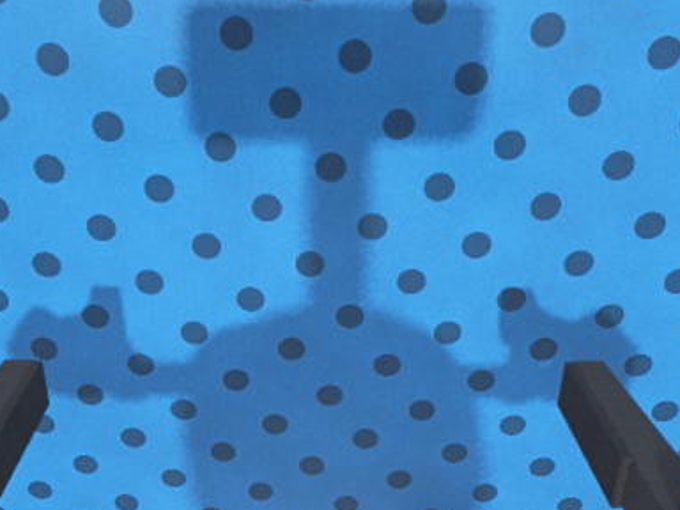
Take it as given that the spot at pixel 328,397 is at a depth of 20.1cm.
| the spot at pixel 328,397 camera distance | 20.1cm. |
